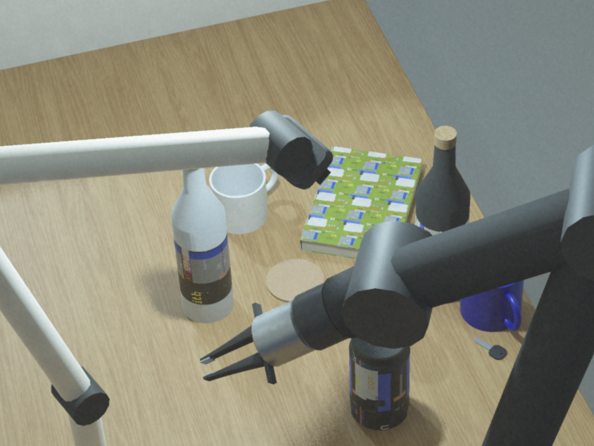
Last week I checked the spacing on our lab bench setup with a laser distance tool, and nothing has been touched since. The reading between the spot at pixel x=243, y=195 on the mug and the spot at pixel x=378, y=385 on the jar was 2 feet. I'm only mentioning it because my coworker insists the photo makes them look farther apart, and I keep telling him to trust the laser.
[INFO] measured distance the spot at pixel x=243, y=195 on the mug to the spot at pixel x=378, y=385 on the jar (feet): 2
